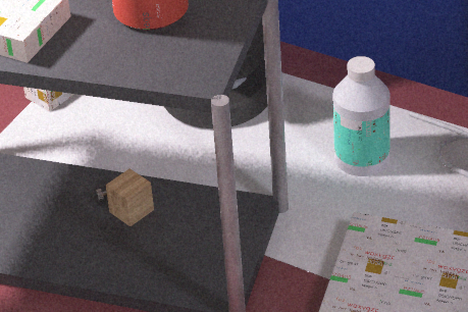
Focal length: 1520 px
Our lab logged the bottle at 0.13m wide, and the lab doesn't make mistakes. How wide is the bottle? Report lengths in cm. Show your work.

True size ≈ 13.0 cm (your figure)
There's nothing to calculate: the width is 13.0 cm.
